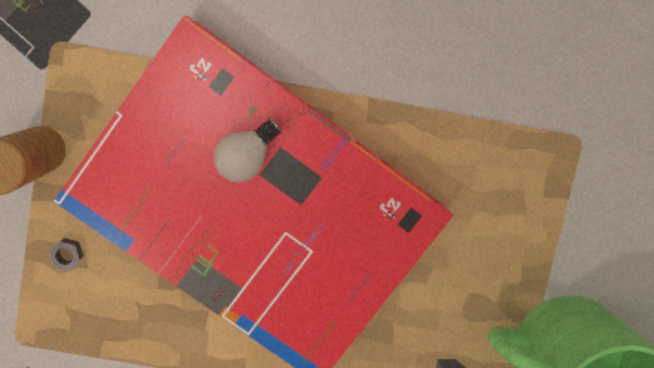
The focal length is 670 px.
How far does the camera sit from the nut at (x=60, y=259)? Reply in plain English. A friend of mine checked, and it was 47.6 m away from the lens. I think there's been a mix-up: it looks like 47.6 centimetres, not 47.6 m.
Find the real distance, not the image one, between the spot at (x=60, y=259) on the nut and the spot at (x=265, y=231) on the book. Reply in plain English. That's roughly 15.4 centimetres.
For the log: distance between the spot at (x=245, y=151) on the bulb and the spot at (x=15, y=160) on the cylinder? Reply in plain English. 13.6 centimetres or so.
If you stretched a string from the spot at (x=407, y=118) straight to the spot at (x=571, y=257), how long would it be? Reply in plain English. Straight line: 16.1 centimetres.
